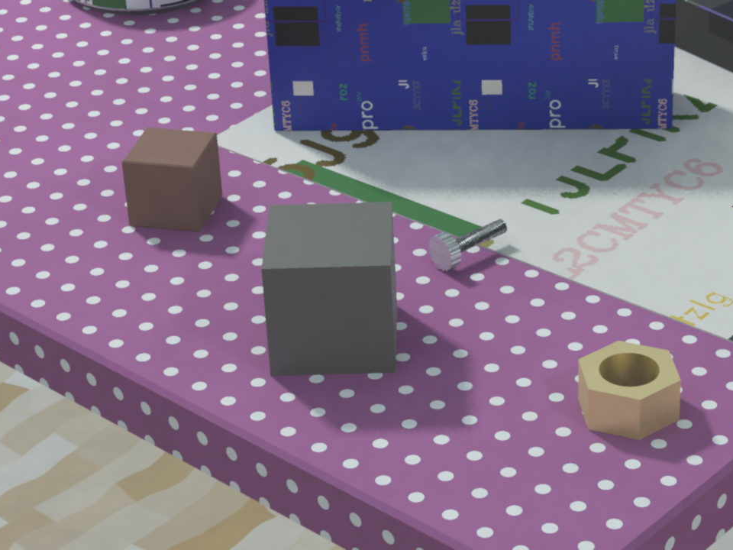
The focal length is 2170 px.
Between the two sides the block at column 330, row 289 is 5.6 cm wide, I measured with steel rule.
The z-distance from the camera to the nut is 89.1 cm.
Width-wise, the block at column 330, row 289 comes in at 5.6 cm.
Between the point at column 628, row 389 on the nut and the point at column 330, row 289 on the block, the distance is 13.4 cm.
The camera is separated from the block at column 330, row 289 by 92.1 cm.
